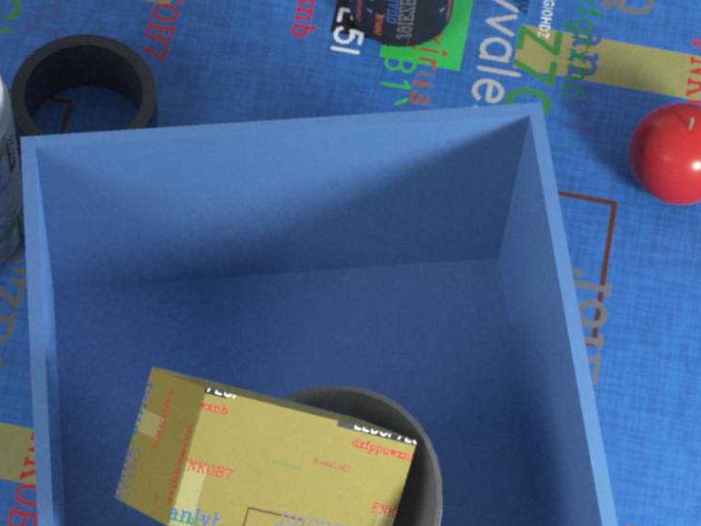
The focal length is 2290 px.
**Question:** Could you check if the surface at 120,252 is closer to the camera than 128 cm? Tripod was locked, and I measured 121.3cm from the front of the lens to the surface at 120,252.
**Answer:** yes

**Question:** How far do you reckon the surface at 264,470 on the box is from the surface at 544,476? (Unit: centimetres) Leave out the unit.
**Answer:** 21

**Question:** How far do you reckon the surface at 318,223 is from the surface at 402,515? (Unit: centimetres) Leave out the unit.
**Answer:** 19.4

